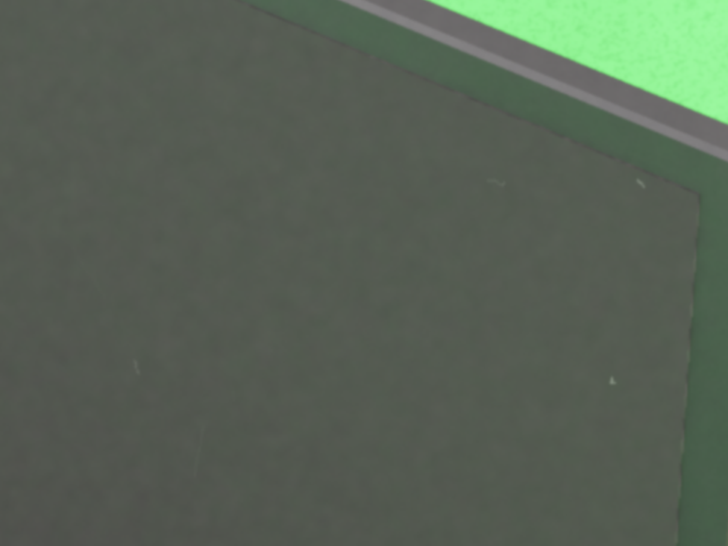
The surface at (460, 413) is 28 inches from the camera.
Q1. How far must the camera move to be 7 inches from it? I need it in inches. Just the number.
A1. 21

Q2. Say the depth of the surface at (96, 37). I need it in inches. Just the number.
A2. 28.1

